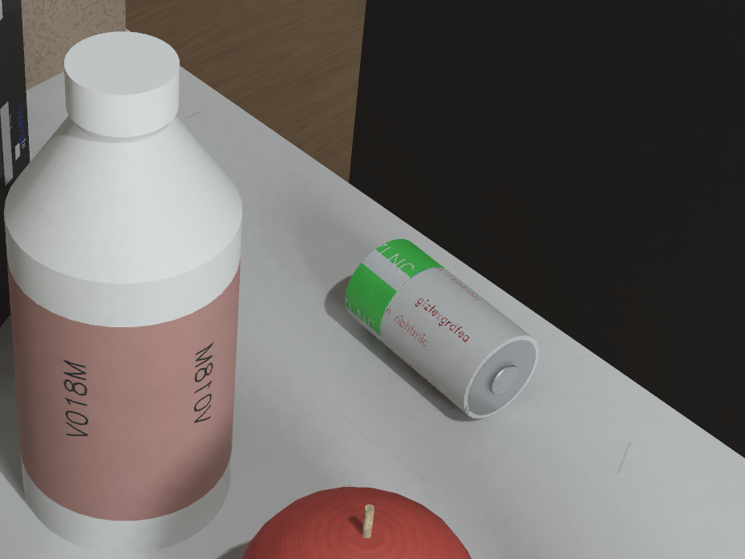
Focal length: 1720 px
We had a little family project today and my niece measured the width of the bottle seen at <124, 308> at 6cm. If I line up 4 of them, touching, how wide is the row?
24cm
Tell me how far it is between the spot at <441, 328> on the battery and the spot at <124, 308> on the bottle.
approx. 13cm
